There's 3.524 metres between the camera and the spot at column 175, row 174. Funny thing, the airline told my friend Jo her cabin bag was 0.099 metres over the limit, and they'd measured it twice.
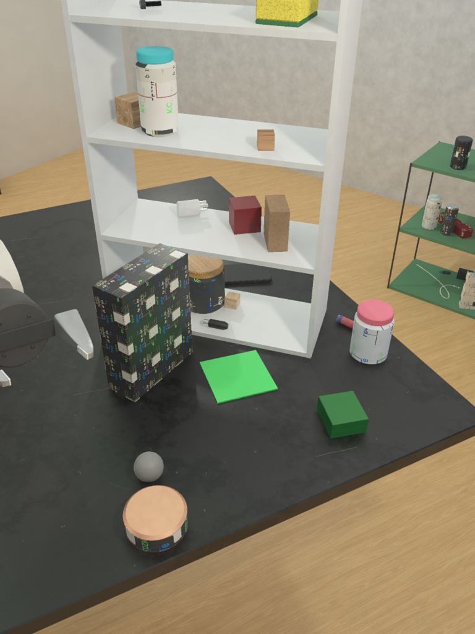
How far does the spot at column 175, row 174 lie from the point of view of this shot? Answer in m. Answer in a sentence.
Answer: I'll go with the given 3.524 metres.
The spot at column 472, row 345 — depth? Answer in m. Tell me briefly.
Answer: 2.258 metres from the camera.
